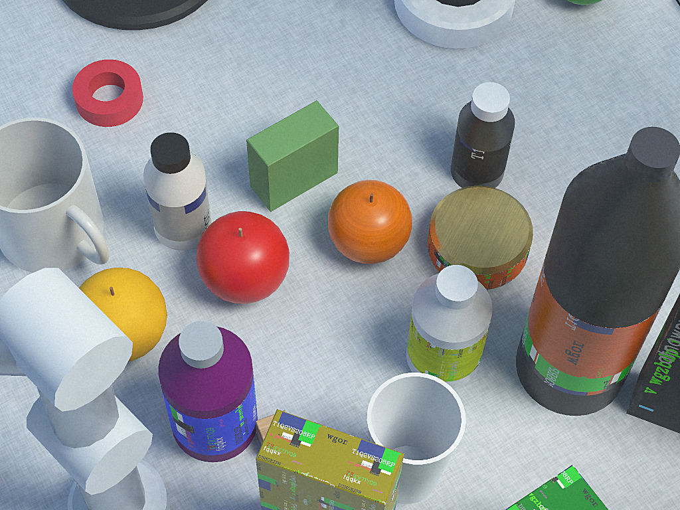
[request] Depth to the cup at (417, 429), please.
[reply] Approximately 39.7 inches
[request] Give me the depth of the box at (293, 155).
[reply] Approximately 42.9 inches
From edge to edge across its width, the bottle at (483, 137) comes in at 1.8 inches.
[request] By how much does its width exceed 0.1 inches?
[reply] 1.7 inches
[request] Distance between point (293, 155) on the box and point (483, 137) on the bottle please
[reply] Approximately 6 inches
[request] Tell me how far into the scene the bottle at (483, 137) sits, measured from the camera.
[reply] Approximately 42.3 inches
